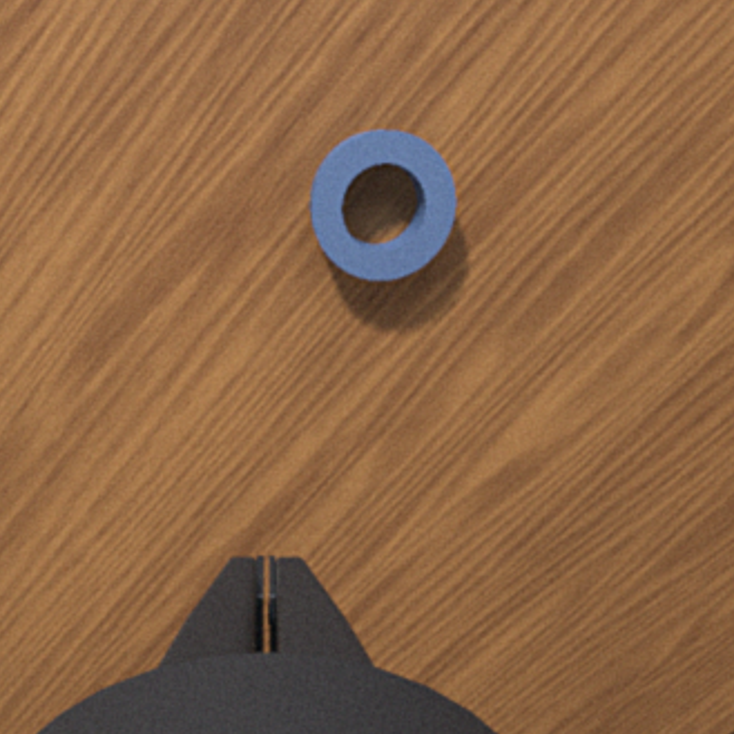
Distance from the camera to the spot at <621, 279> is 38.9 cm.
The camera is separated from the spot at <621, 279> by 38.9 cm.
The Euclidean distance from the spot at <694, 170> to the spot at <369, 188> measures 14.9 cm.
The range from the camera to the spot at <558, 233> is 37.8 cm.
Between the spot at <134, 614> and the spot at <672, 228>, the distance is 34.3 cm.
